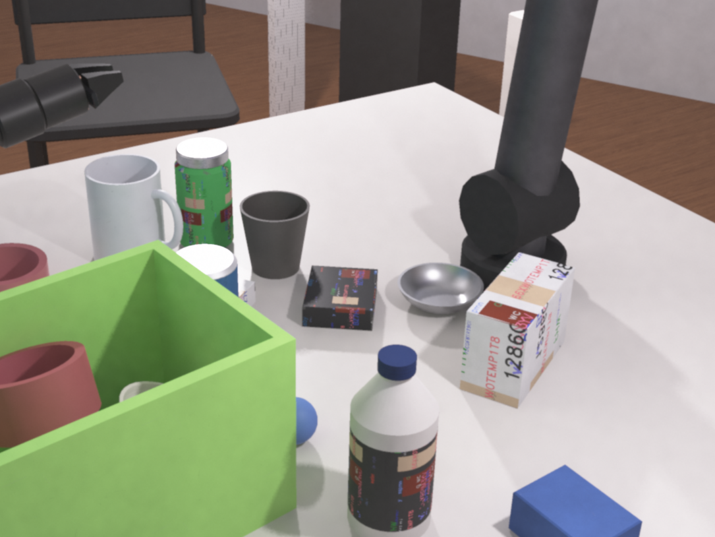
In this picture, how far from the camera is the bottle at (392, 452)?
Roughly 81.1 cm.

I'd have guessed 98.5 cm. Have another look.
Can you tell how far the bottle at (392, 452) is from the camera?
Roughly 81.1 cm.

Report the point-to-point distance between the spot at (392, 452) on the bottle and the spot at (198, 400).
Roughly 15.4 cm.

